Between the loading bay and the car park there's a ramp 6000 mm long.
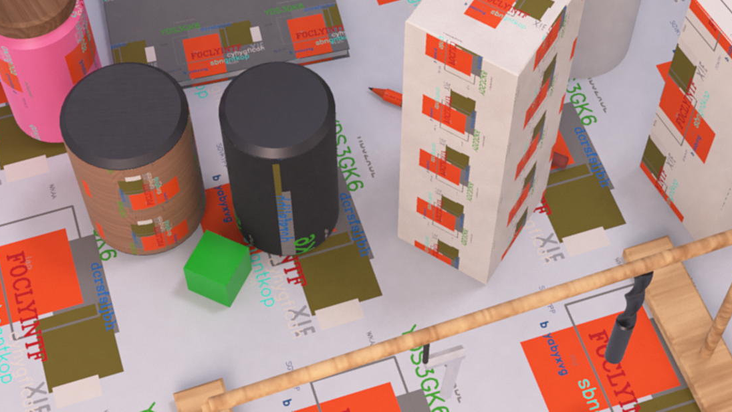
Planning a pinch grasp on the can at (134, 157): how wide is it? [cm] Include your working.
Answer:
Distance from the camera ≈ 81.8 cm
Endpoints: (76, 178), (194, 139)
Apparent size = √((194 - 76)² + (178 - 139)²) = 124 px
Focal length ≈ 1410 px
True size = distance from the camera × apparent size / focal length = 81.8 × 124 / 1410 = 7.2 cm
